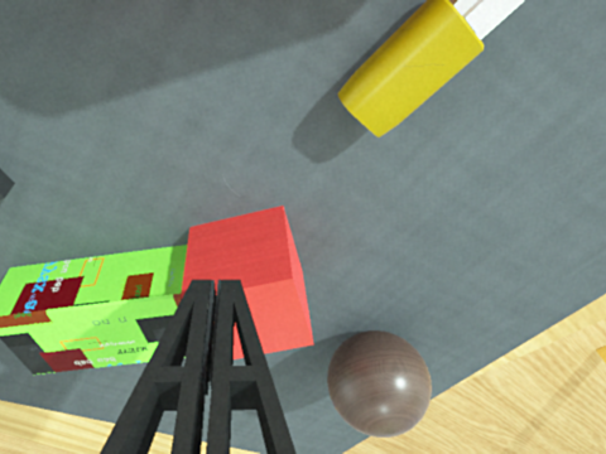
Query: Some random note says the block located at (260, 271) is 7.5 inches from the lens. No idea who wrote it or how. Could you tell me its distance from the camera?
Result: 4.8 inches
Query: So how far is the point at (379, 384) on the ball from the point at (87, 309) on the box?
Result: 4.3 inches
